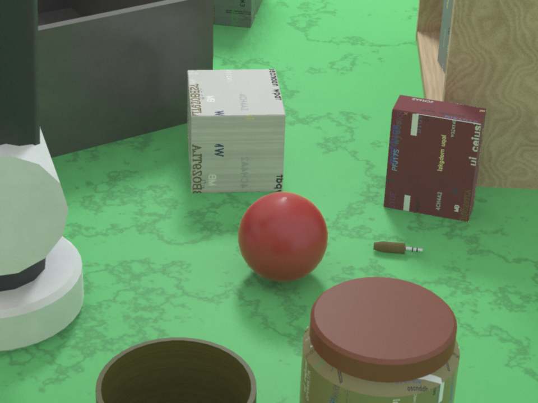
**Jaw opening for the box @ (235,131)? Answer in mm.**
79 millimetres

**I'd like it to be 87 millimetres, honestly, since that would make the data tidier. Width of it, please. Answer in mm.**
79 millimetres

